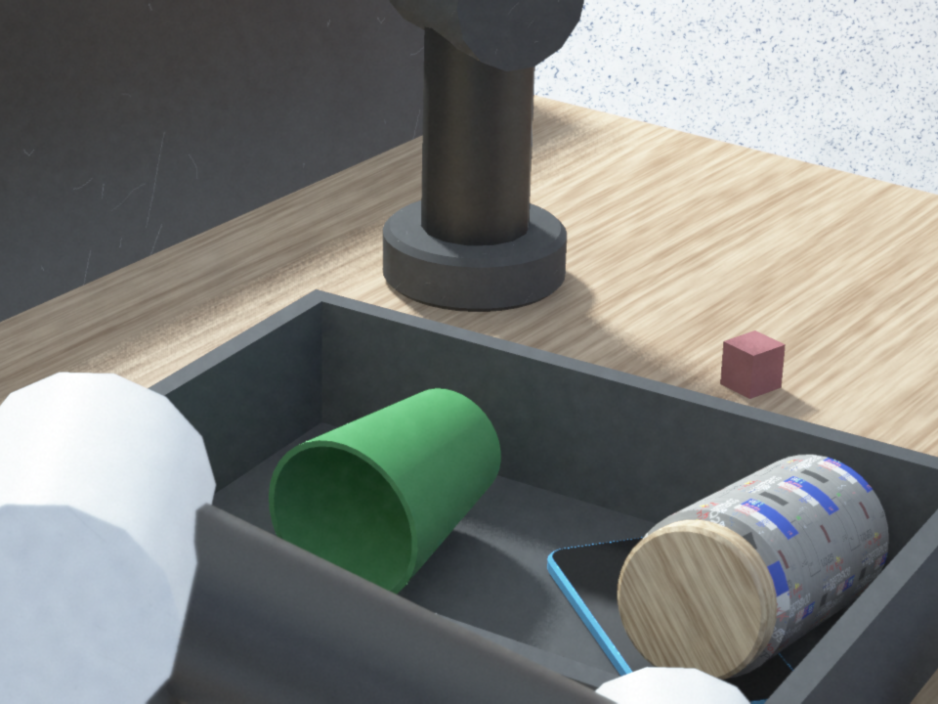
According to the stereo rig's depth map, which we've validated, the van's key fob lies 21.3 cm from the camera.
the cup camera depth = 115.5 cm
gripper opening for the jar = 7.1 cm
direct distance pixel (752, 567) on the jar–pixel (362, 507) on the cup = 25 cm
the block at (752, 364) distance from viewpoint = 131.1 cm
